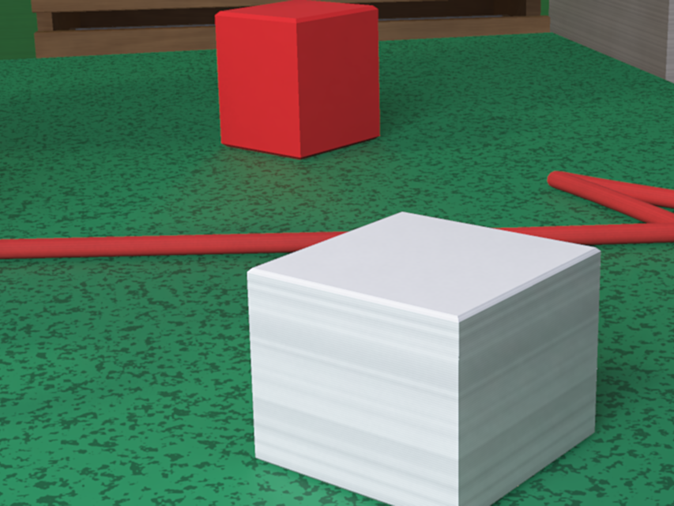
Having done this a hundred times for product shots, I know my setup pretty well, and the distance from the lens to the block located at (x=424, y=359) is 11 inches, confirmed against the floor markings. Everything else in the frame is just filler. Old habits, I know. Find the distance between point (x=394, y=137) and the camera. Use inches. Approx. 25.6 inches
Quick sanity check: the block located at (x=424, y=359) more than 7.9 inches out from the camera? Yes
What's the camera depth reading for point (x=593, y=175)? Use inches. Approx. 22.5 inches
